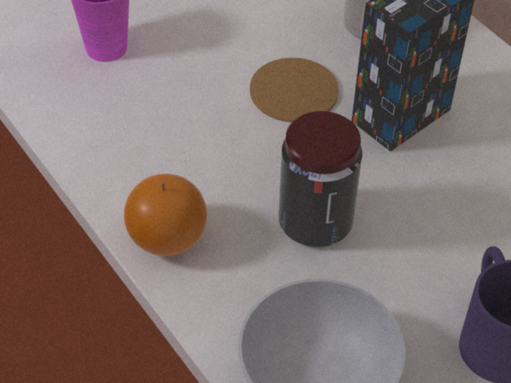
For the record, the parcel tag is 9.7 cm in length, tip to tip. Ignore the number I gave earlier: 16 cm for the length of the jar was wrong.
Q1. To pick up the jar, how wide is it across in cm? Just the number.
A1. 7.3

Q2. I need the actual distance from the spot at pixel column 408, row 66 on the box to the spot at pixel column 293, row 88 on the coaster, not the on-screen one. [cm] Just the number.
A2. 18

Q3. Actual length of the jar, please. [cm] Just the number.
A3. 13.6

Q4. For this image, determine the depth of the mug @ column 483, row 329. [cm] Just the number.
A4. 92.6

